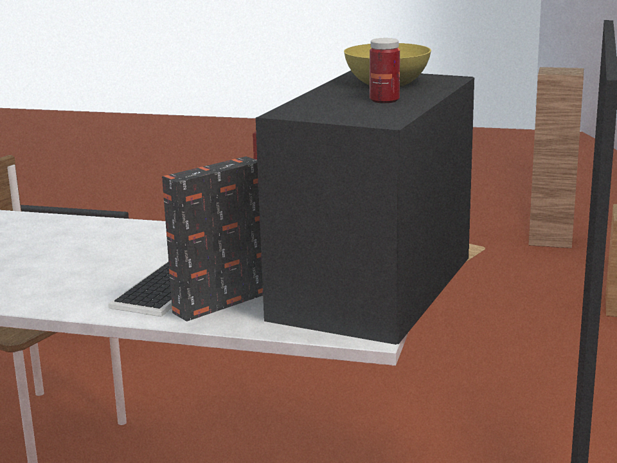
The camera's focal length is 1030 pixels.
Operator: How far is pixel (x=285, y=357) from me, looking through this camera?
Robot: Roughly 12.3 feet from the viewpoint.
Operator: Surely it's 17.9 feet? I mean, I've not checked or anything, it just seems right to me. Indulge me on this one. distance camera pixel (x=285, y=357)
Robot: Approximately 12.3 feet.
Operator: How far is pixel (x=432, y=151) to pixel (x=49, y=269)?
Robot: 3.2 feet
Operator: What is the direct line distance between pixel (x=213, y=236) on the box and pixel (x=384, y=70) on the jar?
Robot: My estimate is 1.6 feet.
